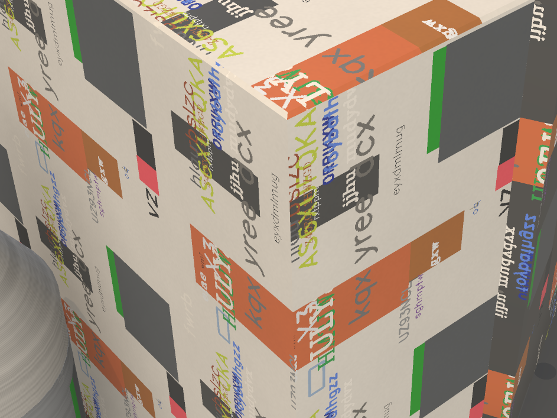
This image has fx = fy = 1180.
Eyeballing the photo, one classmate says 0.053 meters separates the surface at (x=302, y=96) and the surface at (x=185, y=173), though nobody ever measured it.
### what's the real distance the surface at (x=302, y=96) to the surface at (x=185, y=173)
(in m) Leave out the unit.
0.045

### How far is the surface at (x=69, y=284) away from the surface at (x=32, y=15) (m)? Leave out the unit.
0.09

